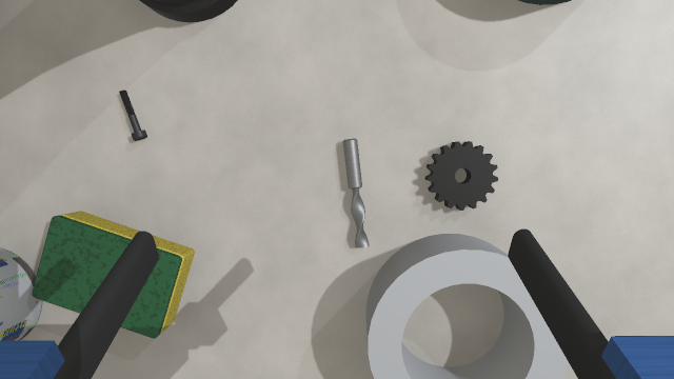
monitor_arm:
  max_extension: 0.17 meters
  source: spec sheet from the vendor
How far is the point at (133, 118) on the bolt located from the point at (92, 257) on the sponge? approximately 0.095 meters
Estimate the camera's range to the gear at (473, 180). approximately 0.262 meters
